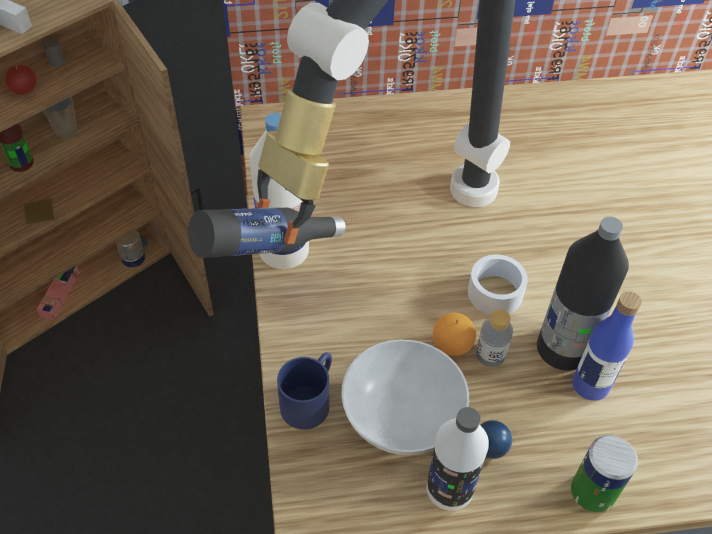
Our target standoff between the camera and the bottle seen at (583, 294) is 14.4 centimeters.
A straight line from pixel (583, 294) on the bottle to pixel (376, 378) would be 34.5 centimeters long.
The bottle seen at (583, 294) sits 124.7 centimeters from the camera.
